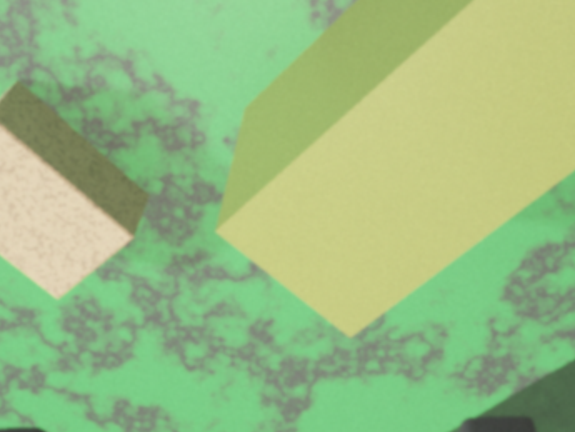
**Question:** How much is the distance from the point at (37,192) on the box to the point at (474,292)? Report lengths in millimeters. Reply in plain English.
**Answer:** About 179 mm apart.

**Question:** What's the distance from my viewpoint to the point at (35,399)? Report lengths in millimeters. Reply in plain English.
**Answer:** I'd estimate 404 mm.

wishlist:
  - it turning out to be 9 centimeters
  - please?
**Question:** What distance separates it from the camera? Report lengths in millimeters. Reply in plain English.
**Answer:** Roughly 404 mm from the viewpoint.

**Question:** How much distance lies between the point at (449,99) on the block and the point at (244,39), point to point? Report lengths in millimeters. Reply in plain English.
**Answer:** 105 mm

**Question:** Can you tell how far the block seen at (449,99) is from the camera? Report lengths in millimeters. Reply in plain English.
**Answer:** 220 mm.

